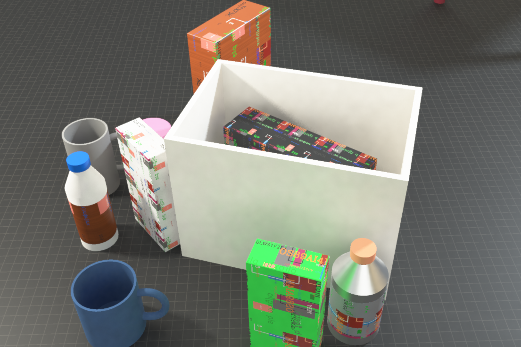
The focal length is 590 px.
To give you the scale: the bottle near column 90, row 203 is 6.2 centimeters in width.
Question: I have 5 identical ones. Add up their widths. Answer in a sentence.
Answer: Going by the figure you gave, it's 31 centimeters.

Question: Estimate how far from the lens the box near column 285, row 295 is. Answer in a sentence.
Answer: The depth is 75 centimeters.

